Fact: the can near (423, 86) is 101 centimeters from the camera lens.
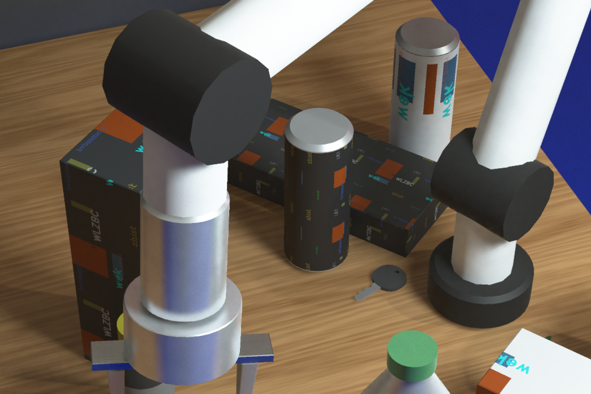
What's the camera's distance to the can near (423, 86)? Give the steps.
Distance ≈ 101.0 cm (from the question)
So the depth is 101.0 cm.
